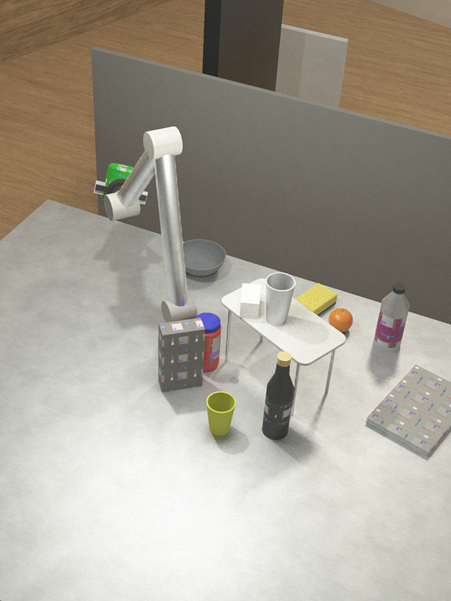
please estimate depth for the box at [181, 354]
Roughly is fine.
Approximately 209cm
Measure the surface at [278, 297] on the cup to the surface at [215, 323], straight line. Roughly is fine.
Approximately 20cm
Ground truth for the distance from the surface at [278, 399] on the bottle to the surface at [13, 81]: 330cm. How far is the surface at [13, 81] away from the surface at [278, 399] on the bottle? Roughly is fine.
330cm
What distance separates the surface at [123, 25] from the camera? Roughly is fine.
Approximately 532cm
